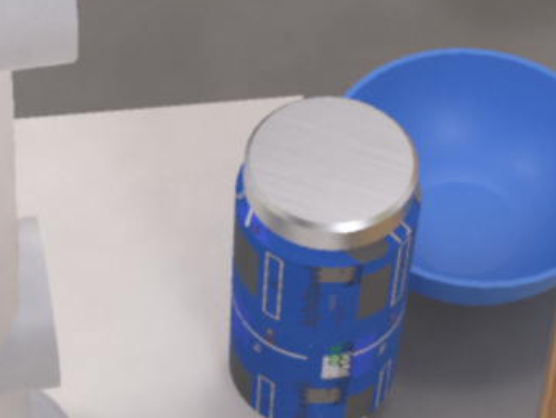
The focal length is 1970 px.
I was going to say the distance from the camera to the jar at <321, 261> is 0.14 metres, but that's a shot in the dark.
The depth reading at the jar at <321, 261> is 0.72 metres.
